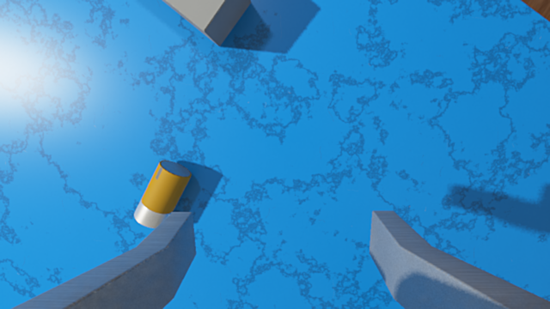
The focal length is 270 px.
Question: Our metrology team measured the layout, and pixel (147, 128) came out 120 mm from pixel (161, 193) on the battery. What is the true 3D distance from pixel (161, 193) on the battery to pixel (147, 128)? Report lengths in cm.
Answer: 12

